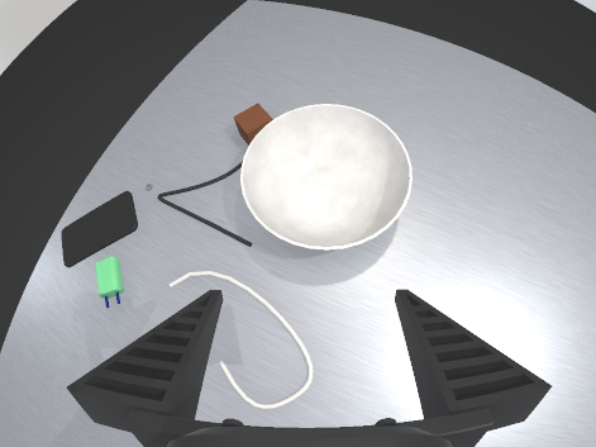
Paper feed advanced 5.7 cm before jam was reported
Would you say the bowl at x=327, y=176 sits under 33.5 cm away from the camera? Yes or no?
No
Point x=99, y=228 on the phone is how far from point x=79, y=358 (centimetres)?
18.6 cm
